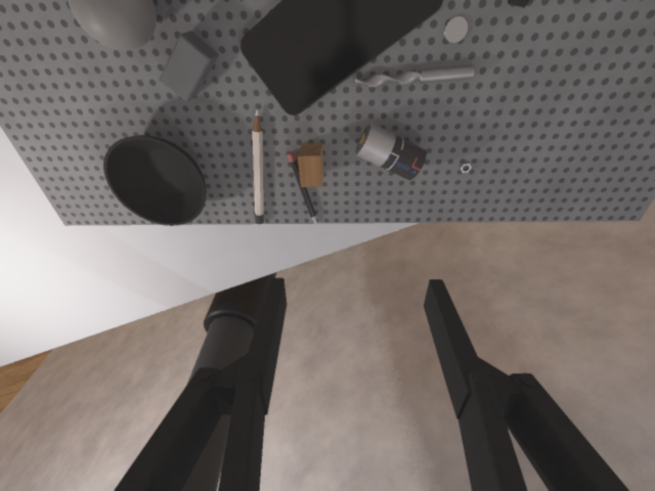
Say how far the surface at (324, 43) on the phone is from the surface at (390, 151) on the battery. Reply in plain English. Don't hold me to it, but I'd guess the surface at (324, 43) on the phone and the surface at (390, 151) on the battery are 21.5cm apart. My estimate is 10.7cm.
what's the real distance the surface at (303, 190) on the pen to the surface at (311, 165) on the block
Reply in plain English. Just about 5.1cm.
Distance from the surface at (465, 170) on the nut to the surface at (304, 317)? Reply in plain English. Just about 55cm.
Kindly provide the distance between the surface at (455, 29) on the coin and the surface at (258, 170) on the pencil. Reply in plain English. Approximately 21.9cm.
